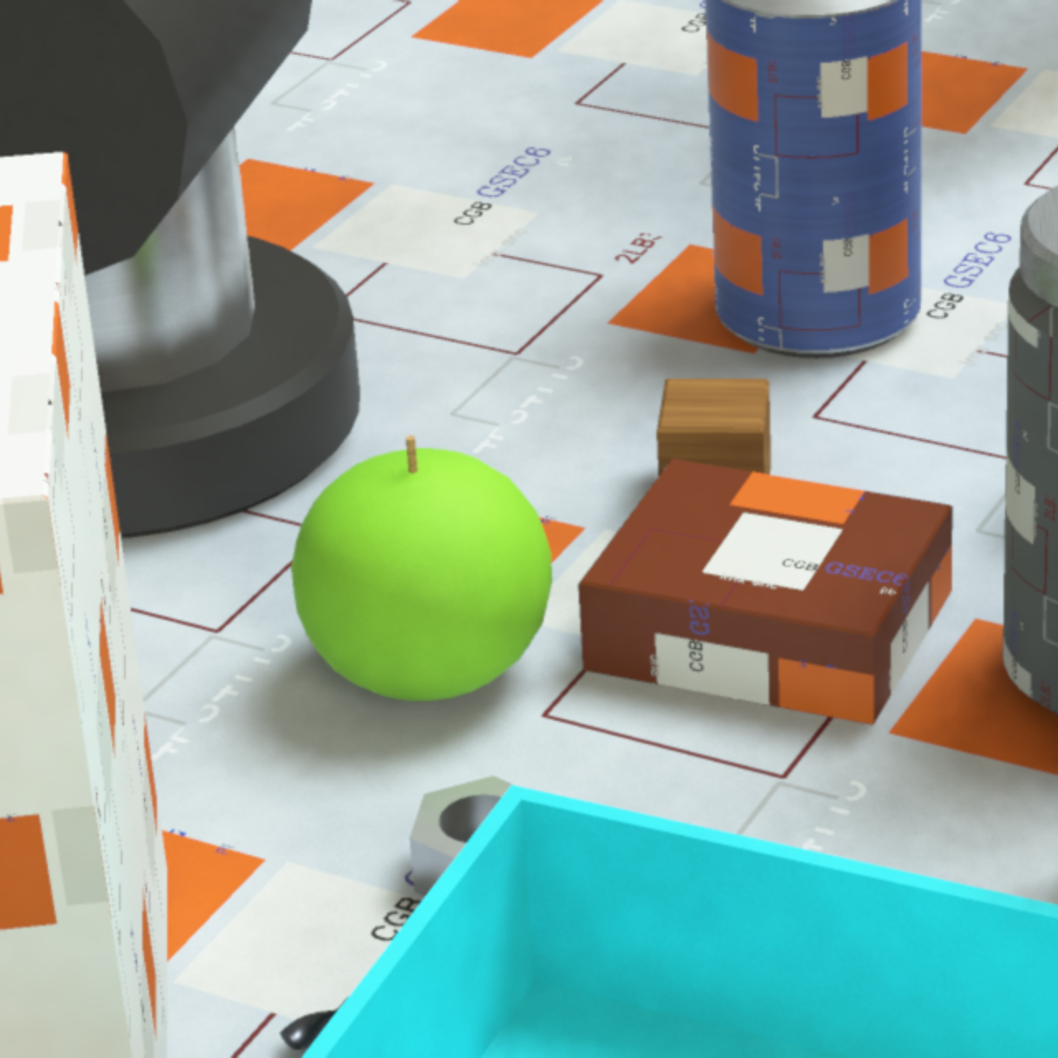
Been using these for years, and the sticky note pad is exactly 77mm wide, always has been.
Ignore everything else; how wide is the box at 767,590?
It measures about 94mm.
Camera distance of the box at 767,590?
I'd estimate 935mm.
